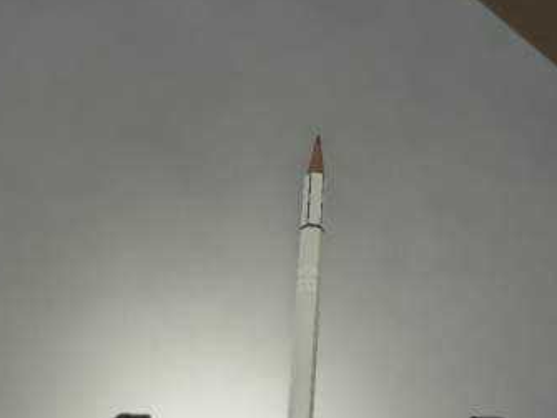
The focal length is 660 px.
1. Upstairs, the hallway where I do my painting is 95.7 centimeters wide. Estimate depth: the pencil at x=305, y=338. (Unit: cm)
20.2
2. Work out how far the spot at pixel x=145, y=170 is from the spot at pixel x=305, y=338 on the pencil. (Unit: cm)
8.1
